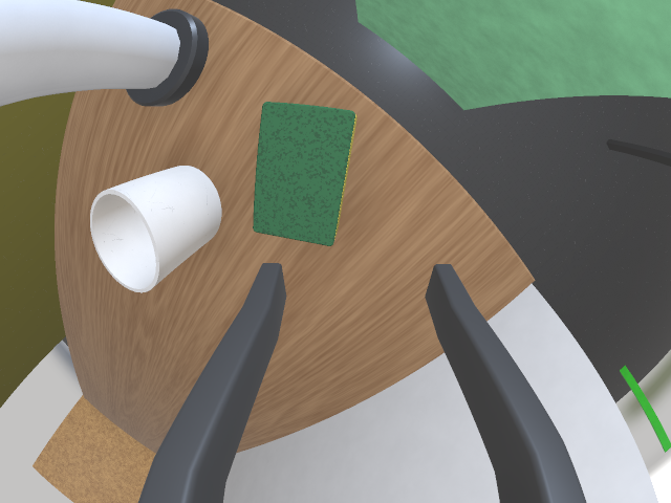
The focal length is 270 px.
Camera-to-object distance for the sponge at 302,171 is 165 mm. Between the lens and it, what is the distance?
165 mm.
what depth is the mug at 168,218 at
150 mm.
